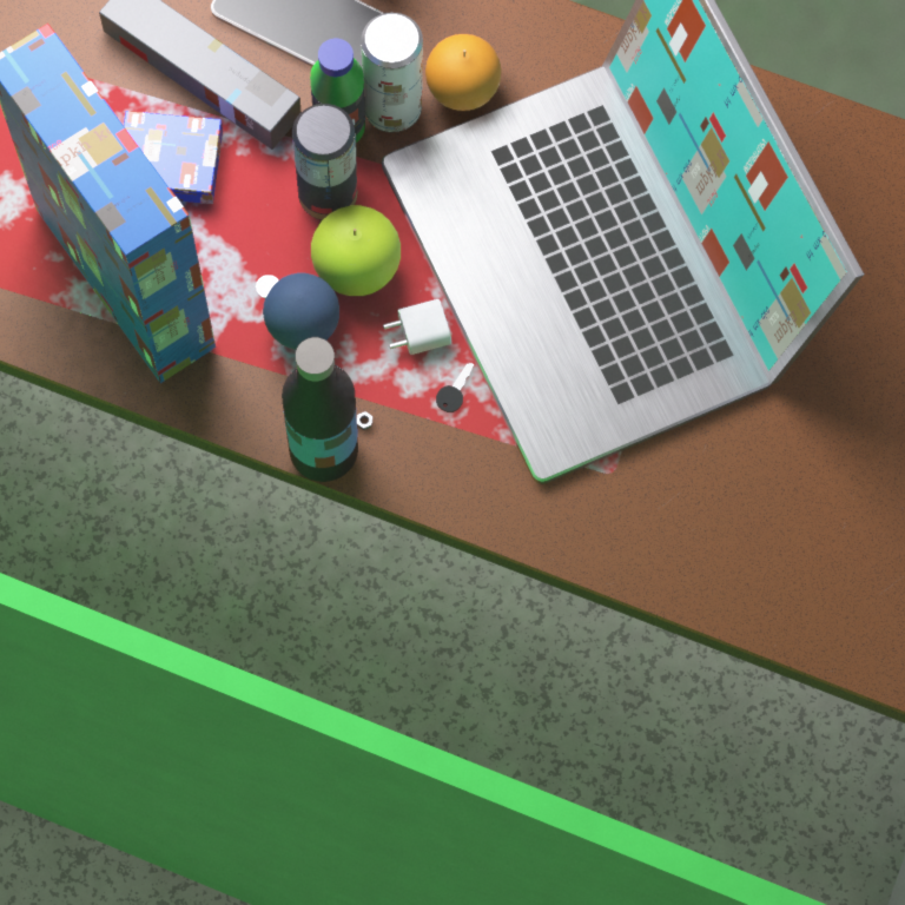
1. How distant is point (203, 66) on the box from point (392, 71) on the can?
0.2 meters
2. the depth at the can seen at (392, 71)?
2.13 meters
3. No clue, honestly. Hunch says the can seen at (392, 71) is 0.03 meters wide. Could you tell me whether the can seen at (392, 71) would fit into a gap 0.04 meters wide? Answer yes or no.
no
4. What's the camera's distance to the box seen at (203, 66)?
2.23 meters
